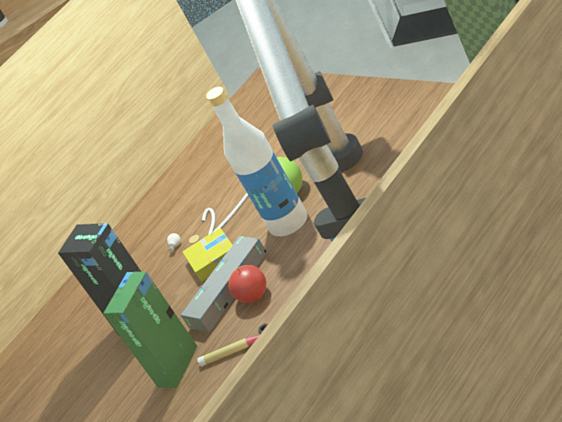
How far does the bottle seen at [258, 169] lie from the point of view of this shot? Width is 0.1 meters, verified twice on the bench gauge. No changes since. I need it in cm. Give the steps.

True size ≈ 10.0 cm, as given
Opposite edges: (234, 171), (272, 149)
Size in the image = √((272 − 234)² + (171 − 149)²) = 44 px
Focal length ≈ 1230 px
Distance from the camera = focal length × true size / size in the image = 1230 × 10.0 / 44 = 279.5 cm
